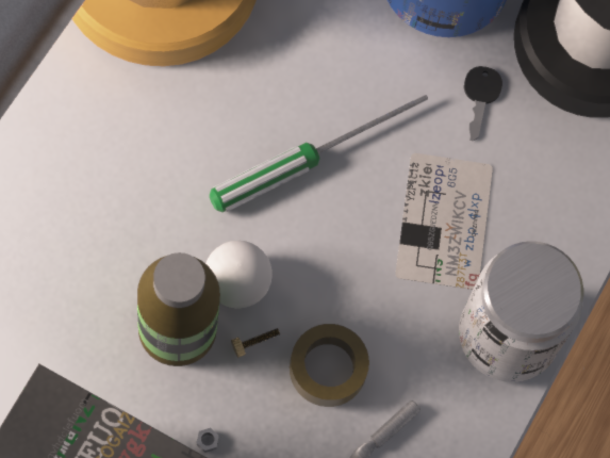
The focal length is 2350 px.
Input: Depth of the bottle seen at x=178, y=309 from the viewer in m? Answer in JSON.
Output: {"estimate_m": 1.391}
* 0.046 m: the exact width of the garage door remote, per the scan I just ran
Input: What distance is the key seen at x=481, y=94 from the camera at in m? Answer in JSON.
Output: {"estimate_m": 1.547}
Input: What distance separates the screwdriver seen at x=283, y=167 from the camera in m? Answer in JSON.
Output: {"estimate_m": 1.508}
